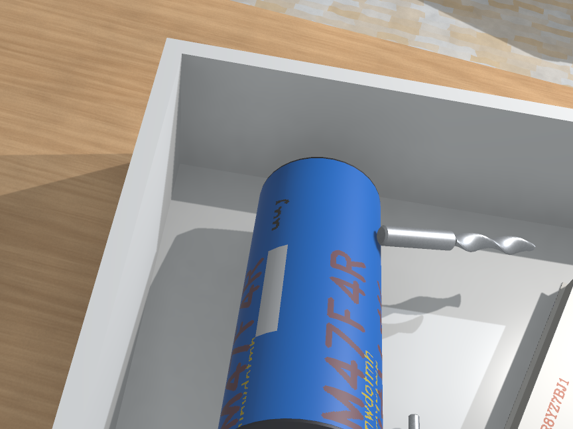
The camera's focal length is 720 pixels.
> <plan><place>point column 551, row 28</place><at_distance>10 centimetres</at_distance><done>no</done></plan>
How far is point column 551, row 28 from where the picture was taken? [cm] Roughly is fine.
148 centimetres
